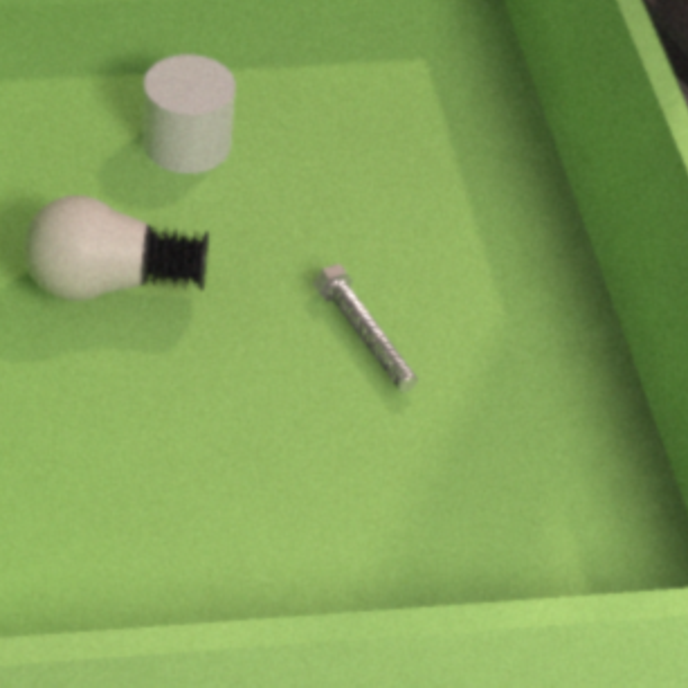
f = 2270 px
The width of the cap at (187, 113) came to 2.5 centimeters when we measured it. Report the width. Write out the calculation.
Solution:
Actual size = 2.5 cm, as given
There's nothing to calculate: the width is 2.5 cm.
